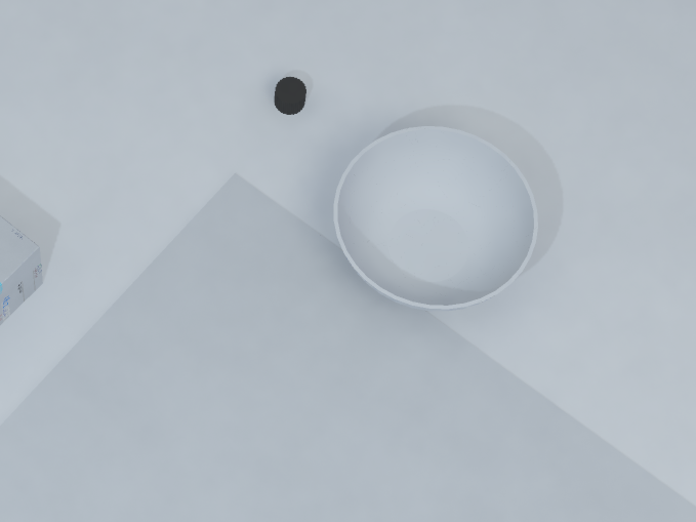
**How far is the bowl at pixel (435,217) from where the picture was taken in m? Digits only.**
1.76

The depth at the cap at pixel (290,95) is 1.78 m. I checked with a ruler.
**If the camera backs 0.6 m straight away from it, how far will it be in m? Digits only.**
2.38

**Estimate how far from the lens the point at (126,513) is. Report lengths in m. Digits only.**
1.63

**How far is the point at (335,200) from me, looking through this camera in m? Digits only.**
1.7

